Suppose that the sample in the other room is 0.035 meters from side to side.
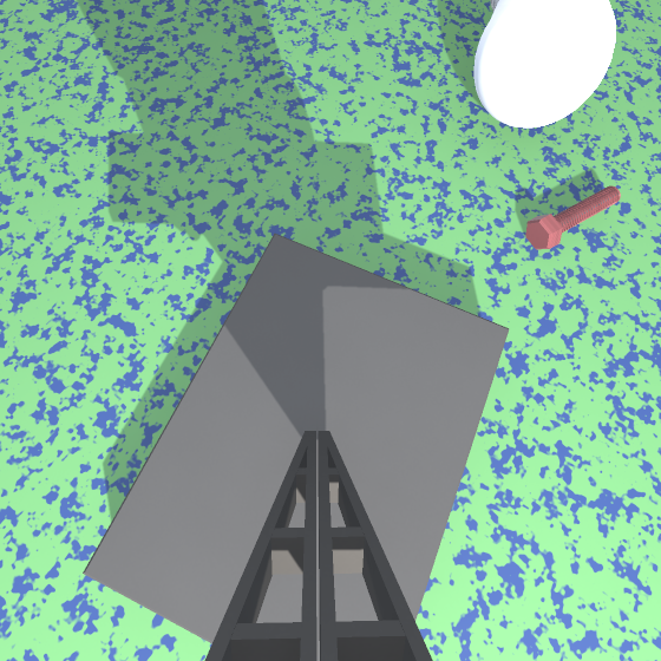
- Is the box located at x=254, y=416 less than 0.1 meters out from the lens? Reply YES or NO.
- NO
